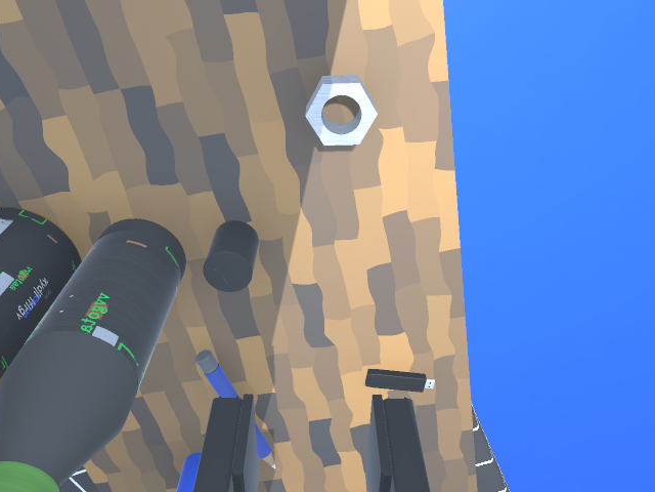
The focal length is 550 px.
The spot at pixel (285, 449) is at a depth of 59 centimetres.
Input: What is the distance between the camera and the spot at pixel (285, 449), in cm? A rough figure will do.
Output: 59 centimetres.
